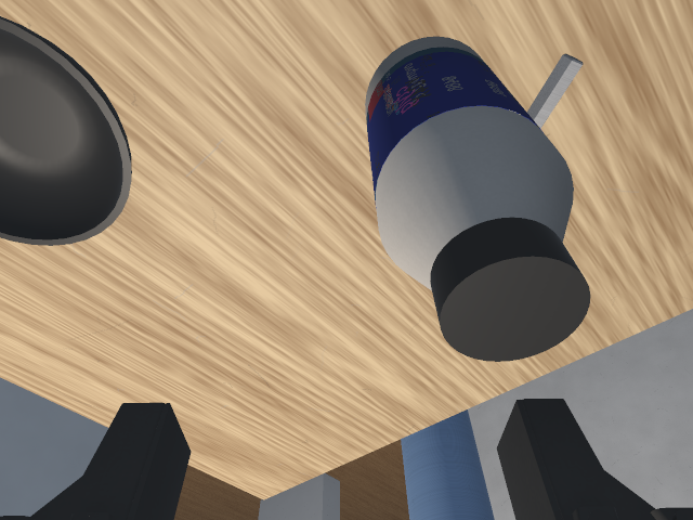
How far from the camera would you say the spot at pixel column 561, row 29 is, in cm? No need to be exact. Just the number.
17
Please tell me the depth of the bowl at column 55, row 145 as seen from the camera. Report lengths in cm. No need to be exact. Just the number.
19
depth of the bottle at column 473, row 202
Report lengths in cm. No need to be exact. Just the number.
10
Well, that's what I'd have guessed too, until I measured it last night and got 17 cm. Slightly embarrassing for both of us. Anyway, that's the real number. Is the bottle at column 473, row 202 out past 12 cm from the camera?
yep
